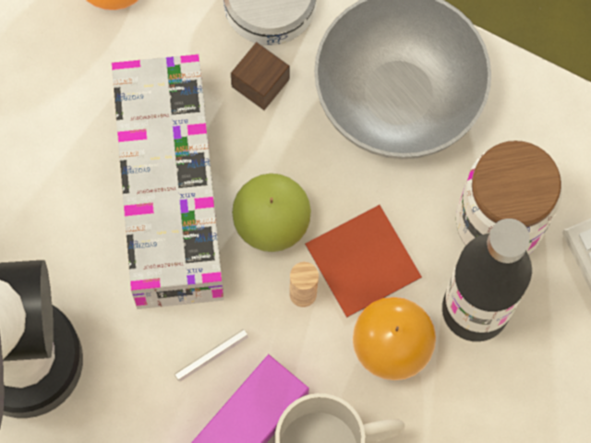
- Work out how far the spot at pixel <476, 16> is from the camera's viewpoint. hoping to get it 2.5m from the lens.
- approximately 2.43m
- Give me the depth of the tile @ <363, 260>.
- approximately 1.56m
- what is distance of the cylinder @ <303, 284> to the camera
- approximately 1.49m
